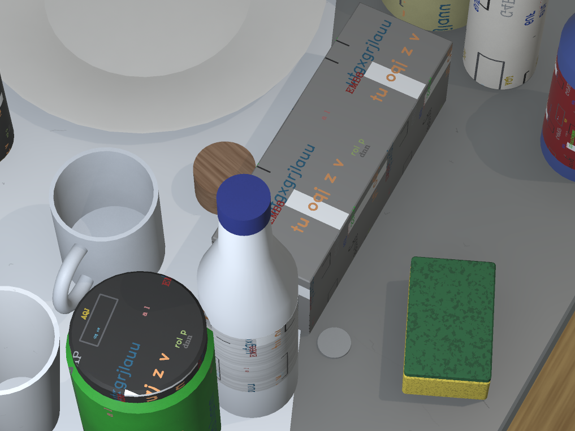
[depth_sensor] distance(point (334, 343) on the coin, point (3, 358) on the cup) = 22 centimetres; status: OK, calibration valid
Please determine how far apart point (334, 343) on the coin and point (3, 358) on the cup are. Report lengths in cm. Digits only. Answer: 22
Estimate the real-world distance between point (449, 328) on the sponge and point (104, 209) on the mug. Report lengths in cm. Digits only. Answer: 25.9
